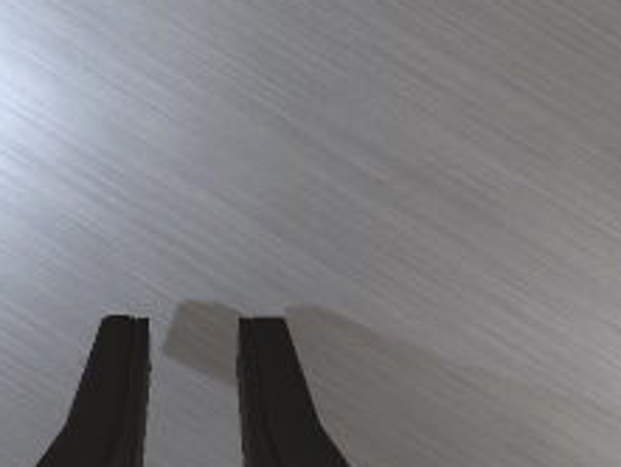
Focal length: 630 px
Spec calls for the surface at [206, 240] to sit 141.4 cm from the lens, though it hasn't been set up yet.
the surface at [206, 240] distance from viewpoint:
9.3 cm
